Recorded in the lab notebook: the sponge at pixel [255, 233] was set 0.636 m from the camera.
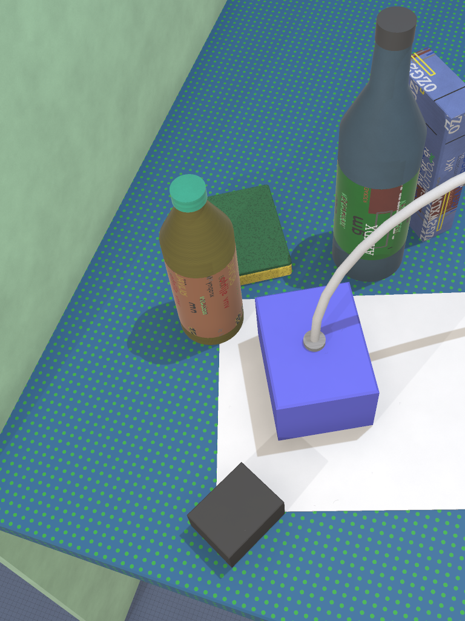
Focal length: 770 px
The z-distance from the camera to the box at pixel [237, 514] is 0.508 m.
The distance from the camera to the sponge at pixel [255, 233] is 0.636 m.
